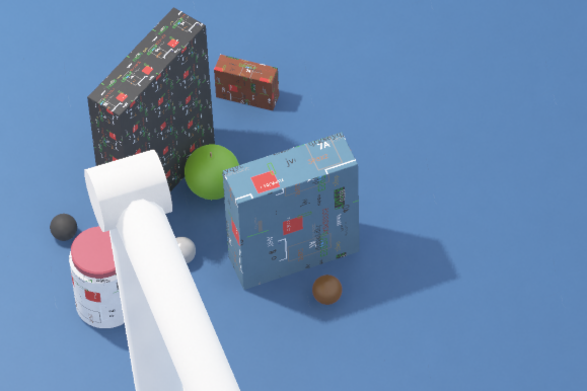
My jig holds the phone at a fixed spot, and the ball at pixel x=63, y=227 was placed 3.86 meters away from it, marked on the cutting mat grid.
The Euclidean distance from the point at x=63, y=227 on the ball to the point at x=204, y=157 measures 0.18 meters.
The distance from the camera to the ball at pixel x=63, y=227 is 3.86 meters.
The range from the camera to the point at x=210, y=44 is 4.05 meters.
